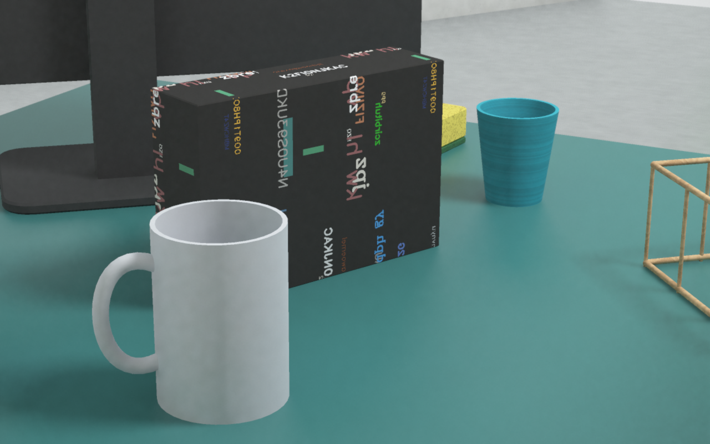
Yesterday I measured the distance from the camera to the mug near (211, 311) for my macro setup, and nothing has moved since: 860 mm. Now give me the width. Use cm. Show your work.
Depth = 86.0 cm (from the question)
Endpoints: (92, 313), (288, 311)
Size in the image = sqrt((288 - 92)^2 + (313 - 311)^2) = 196 px
Focal length ≈ 1460 px
Actual size = depth * size in the image / focal length = 86.0 * 196 / 1460 = 11.5 cm
